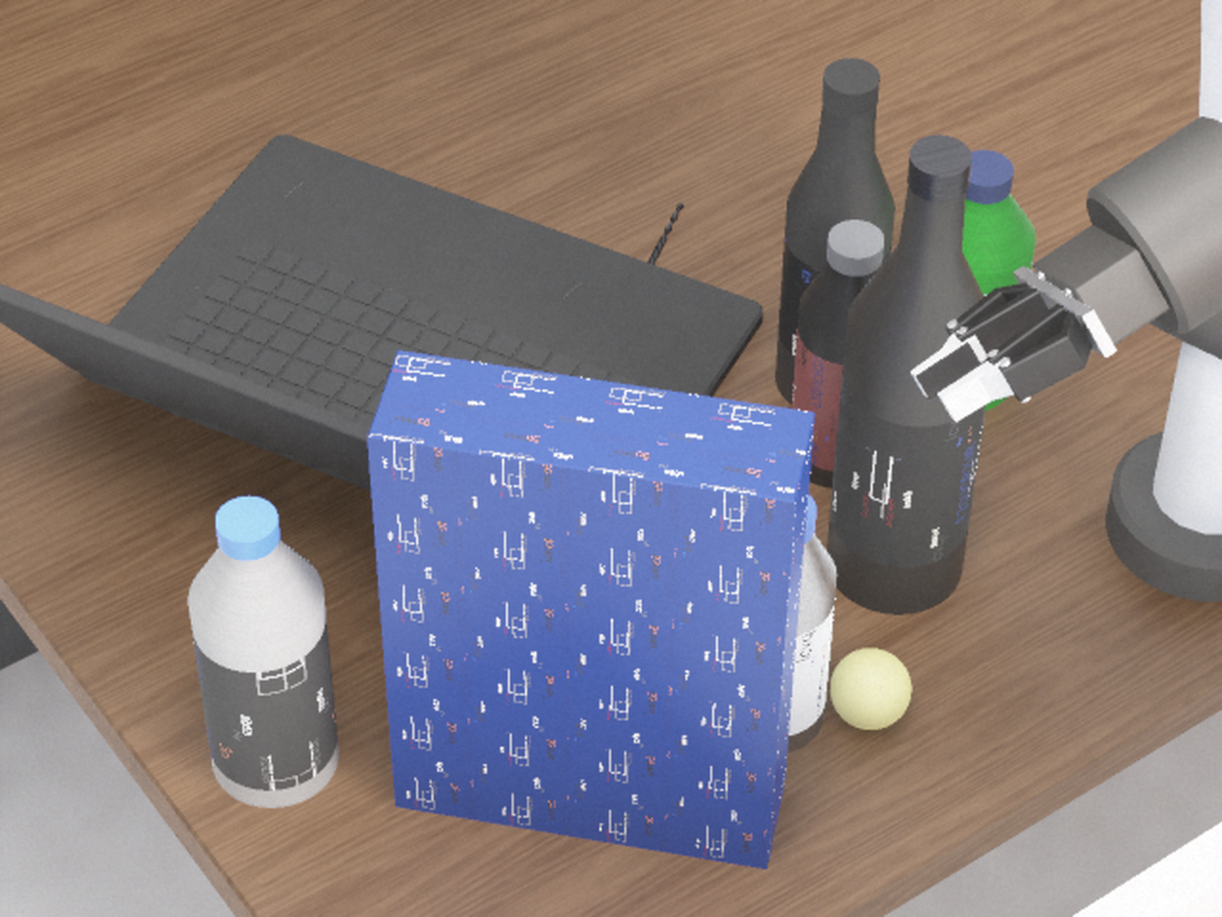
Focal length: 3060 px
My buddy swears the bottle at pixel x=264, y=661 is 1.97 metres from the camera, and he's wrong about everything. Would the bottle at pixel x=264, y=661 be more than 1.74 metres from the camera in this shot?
no
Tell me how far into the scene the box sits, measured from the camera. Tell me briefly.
Roughly 1.43 metres from the viewpoint.
